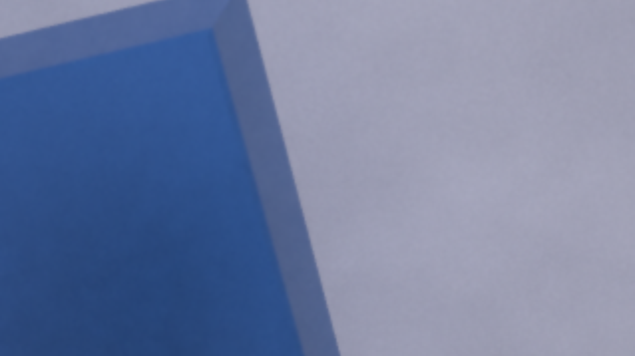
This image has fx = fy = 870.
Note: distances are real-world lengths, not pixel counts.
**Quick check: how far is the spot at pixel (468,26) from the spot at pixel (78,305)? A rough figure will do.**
Approximately 9 centimetres

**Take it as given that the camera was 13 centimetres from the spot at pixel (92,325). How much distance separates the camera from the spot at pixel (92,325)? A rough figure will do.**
13 centimetres

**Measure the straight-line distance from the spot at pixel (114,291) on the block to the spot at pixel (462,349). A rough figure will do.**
Approximately 9 centimetres

